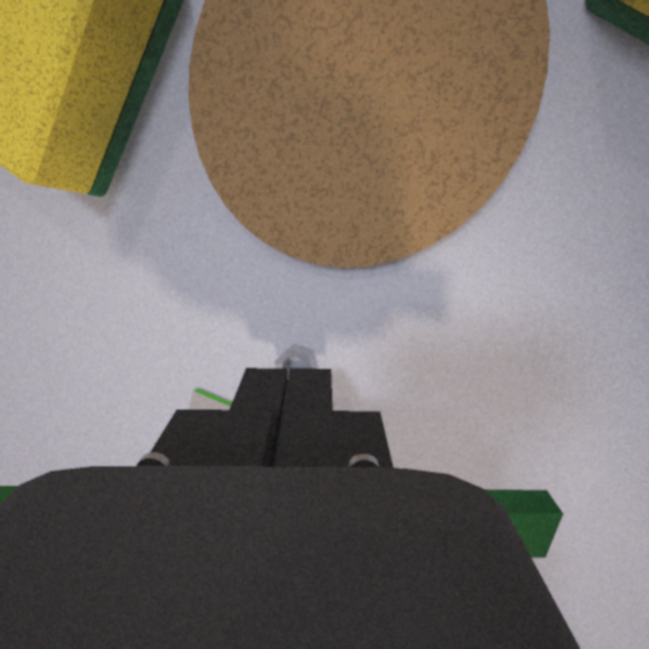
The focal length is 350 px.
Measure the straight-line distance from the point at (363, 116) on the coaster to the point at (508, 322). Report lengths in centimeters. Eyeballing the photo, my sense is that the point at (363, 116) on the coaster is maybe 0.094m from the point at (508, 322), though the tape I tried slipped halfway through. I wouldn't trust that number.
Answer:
7.5 centimeters
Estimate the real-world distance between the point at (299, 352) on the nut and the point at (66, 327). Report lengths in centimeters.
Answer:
10.4 centimeters
